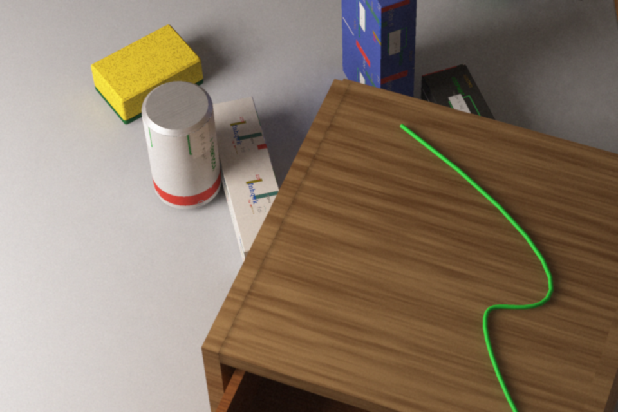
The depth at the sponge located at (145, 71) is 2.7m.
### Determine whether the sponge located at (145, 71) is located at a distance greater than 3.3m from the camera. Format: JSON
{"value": false}

